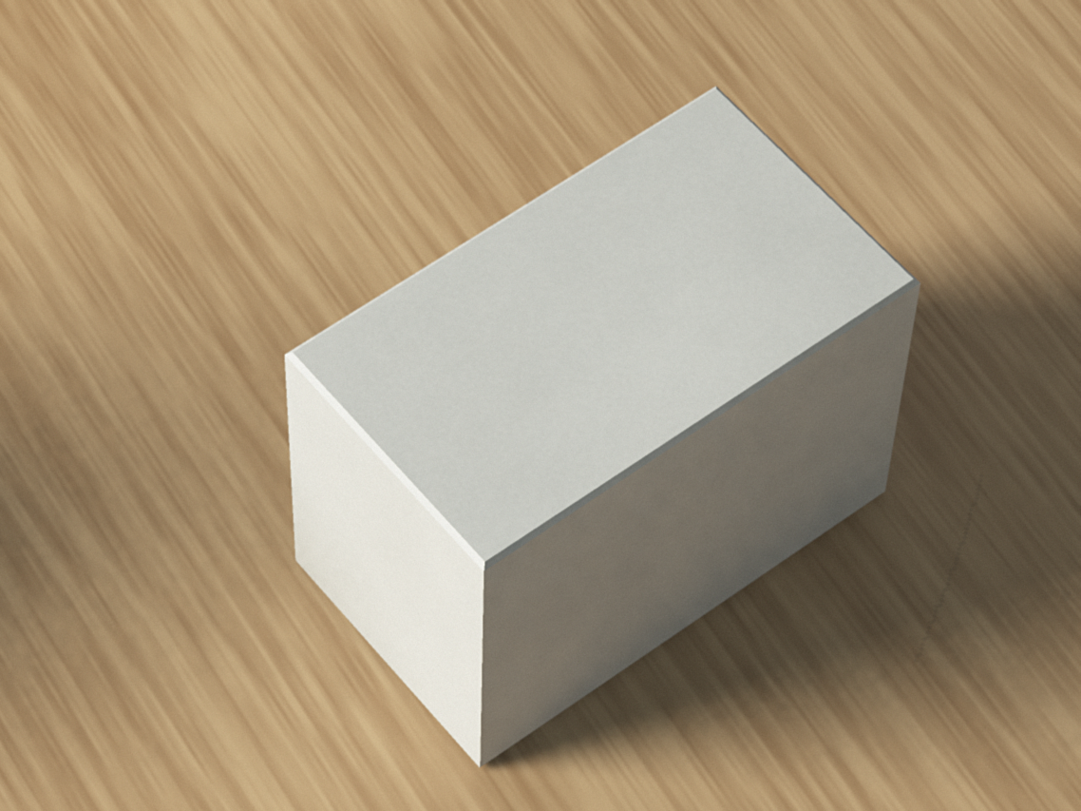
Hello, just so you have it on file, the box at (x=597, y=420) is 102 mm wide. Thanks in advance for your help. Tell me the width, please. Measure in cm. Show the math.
Actual size = 10.2 cm (given)
So the width is 10.2 cm.
